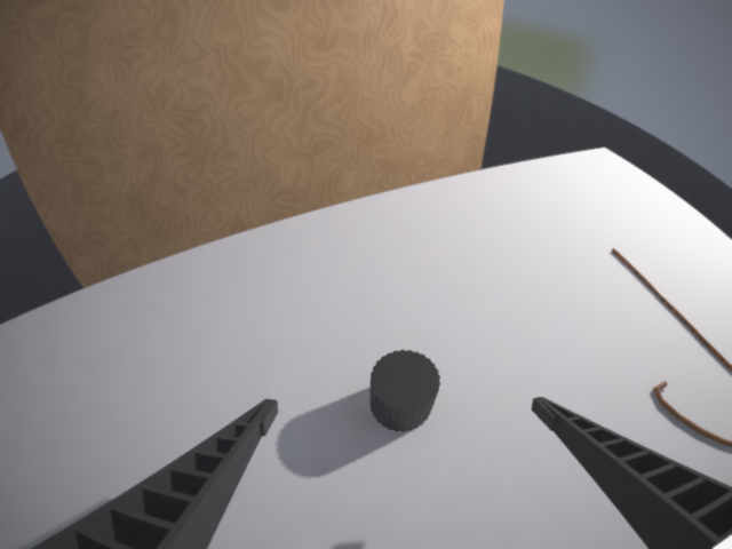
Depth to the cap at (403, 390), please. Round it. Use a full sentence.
The camera sees the cap at (403, 390) at a depth of 6in.
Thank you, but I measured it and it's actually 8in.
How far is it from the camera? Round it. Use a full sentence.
The depth of the cap at (403, 390) is 8in.
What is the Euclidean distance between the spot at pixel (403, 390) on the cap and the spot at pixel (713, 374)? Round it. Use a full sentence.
From the spot at pixel (403, 390) on the cap to the spot at pixel (713, 374) it is 13in.
